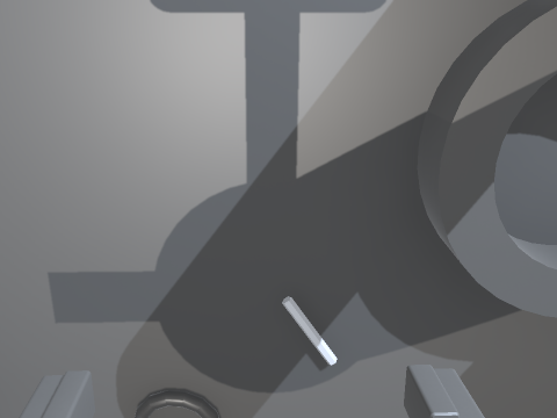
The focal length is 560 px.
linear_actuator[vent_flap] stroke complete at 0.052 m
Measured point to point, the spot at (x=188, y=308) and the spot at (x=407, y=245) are 0.089 m apart.
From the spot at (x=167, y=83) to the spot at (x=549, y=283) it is 0.148 m.
